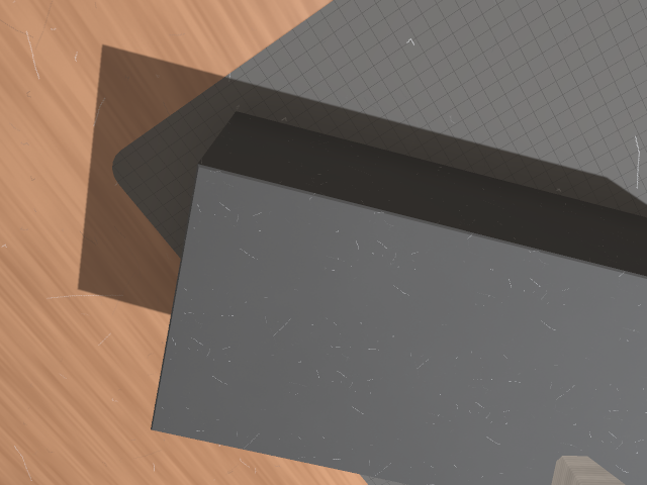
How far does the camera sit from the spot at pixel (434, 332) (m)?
The spot at pixel (434, 332) sits 0.253 metres from the camera.
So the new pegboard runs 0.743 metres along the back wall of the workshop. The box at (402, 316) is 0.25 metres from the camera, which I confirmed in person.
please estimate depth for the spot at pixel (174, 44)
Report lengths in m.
Along the camera's viewing axis, the spot at pixel (174, 44) is 0.299 metres out.
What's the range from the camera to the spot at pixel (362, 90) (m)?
Seen from the camera, the spot at pixel (362, 90) lies at a depth of 0.306 metres.
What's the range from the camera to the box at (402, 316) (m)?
Measured from the camera, the box at (402, 316) is 0.25 metres away.
